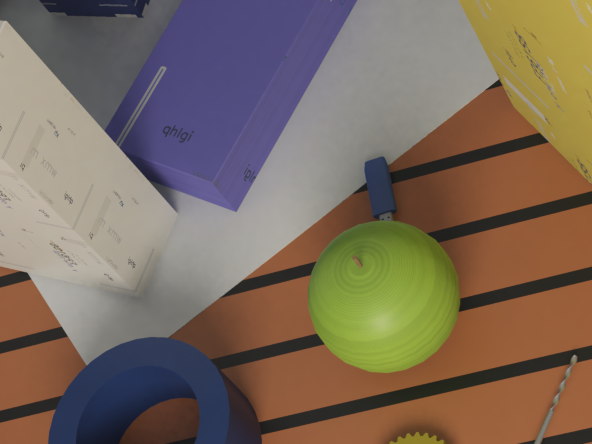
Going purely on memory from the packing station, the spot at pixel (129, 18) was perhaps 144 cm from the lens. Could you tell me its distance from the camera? Around 124.8 cm.
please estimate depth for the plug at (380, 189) Estimated at 110.6 cm.
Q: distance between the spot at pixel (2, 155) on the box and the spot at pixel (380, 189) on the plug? 23.6 cm or so.
